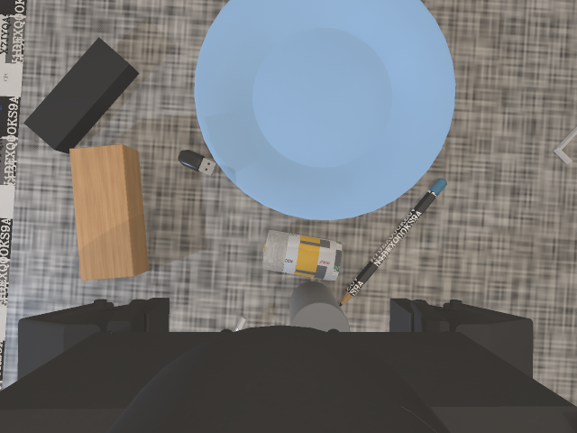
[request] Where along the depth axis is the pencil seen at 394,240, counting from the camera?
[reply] 11.1 inches.
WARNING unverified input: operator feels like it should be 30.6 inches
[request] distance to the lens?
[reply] 11.1 inches.
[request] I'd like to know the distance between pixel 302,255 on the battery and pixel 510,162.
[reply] 8 inches.
